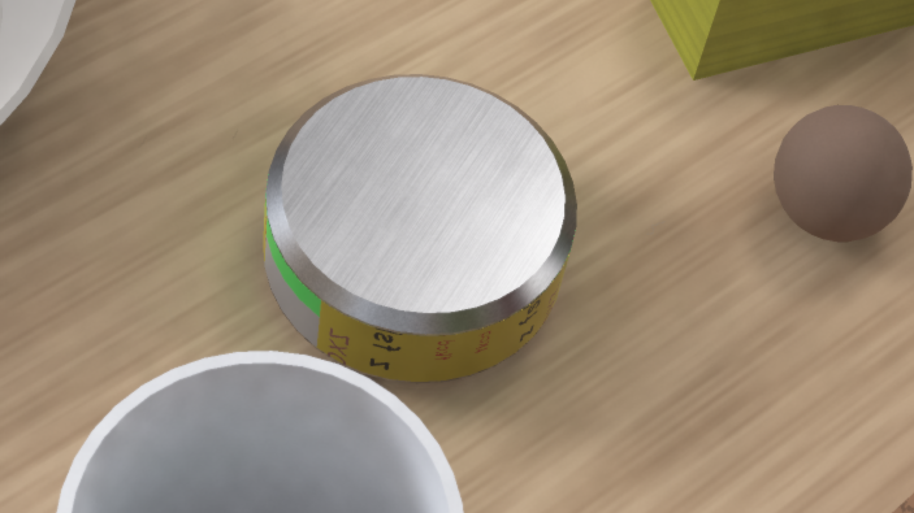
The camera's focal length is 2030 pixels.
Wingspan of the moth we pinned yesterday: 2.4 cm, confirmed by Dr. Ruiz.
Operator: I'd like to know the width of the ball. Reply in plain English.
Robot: I'd say 3.9 cm.
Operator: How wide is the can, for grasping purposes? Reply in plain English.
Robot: 8.3 cm wide.
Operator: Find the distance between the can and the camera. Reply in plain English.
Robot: About 54.2 cm from the camera.
